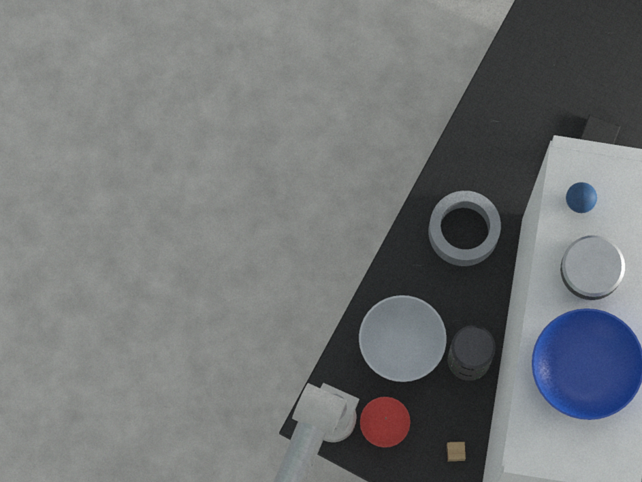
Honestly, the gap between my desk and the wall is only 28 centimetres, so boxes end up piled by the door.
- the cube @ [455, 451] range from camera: 456 centimetres.
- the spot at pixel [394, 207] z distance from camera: 556 centimetres.
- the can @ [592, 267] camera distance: 408 centimetres.
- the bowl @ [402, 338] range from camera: 462 centimetres.
